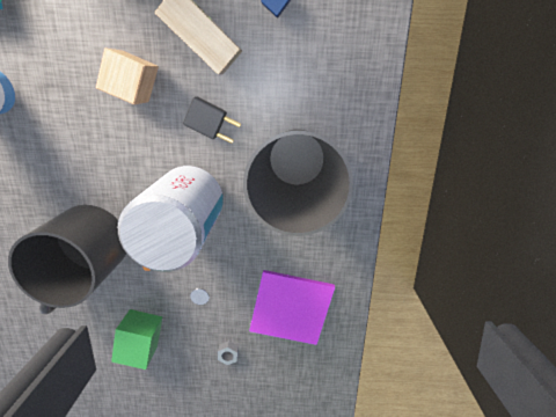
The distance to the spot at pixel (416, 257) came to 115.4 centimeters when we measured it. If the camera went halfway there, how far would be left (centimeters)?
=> 57.7 centimeters.
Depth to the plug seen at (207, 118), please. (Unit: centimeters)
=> 37 centimeters.
